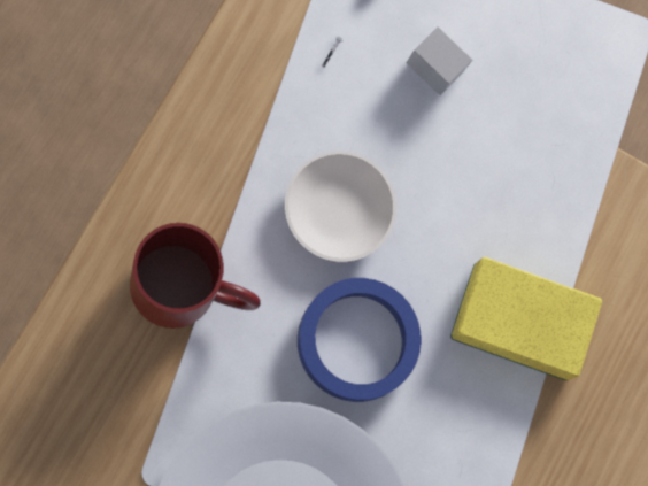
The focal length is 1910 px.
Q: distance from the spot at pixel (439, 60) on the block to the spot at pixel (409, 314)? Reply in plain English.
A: Looks like 0.22 meters.
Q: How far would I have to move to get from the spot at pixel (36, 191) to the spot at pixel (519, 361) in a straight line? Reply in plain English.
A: Looks like 1.06 meters.
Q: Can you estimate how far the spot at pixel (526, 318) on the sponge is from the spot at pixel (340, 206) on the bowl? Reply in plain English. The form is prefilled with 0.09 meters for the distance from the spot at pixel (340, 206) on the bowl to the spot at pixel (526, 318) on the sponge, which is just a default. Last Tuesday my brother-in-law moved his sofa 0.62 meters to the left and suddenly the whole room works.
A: About 0.18 meters.
